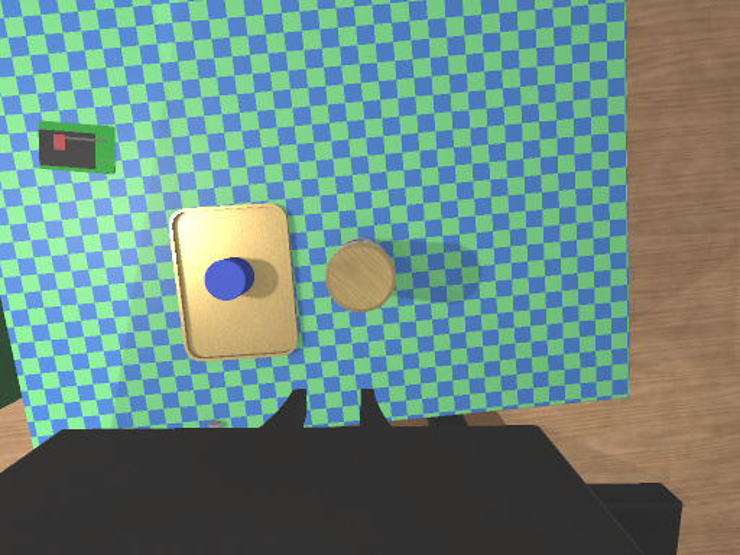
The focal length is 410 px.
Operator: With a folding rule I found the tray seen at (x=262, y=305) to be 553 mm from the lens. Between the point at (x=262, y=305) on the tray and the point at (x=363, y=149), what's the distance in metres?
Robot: 0.247 m
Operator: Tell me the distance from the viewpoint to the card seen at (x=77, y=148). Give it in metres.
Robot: 0.524 m
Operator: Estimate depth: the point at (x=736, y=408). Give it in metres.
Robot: 1.348 m
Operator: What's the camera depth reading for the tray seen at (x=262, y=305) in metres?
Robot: 0.553 m
